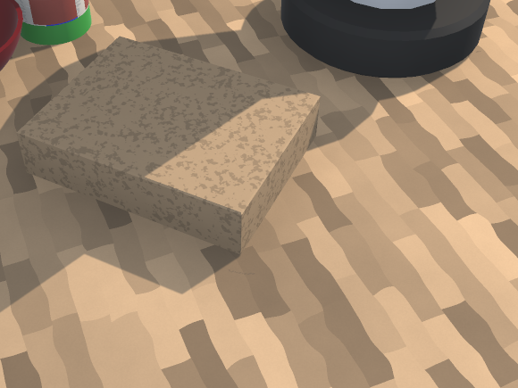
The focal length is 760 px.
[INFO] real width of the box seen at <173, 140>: 14 cm.
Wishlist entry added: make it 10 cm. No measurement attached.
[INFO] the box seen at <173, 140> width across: 14 cm.
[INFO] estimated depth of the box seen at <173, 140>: 39 cm.
